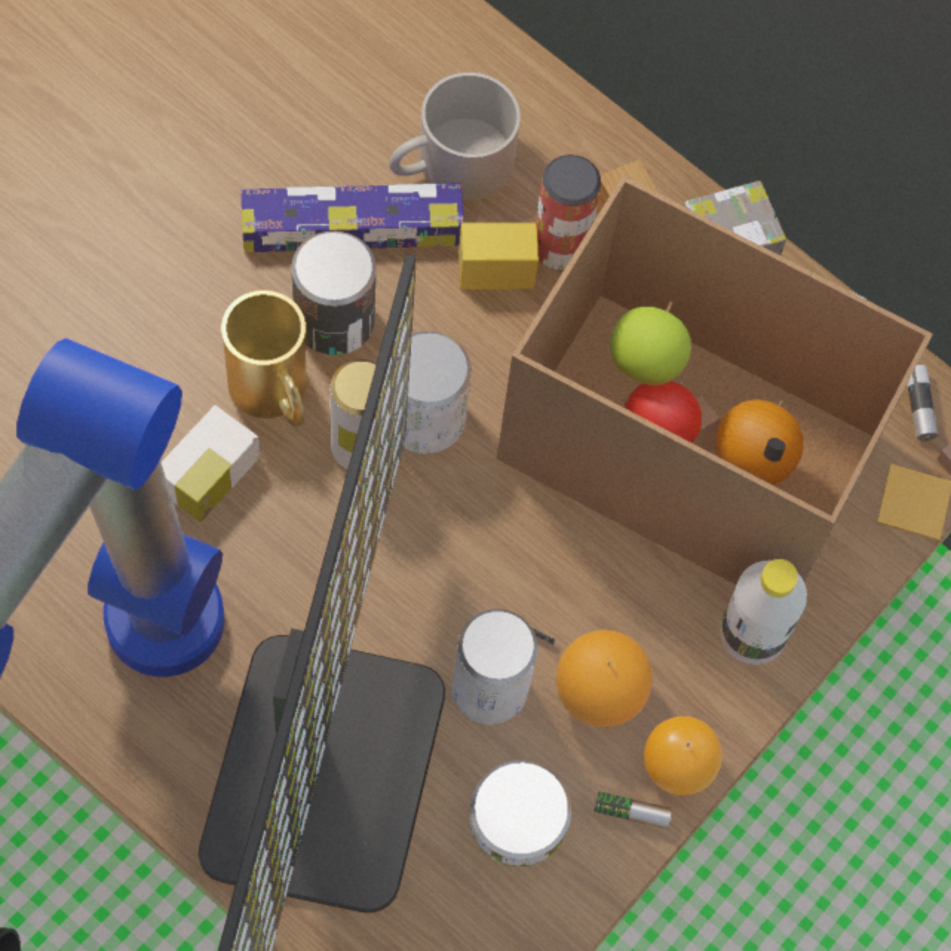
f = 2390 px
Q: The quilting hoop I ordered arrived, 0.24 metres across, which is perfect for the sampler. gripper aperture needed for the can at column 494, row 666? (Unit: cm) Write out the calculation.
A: Depth ≈ 197.4 cm
Edge pixels: (456, 660), (531, 673)
Size in the image = √((531 − 456)² + (673 − 660)²) = 76 px
Actual size = depth × size in the image / focal length = 197.4 × 76 / 2390 = 6.3 cm
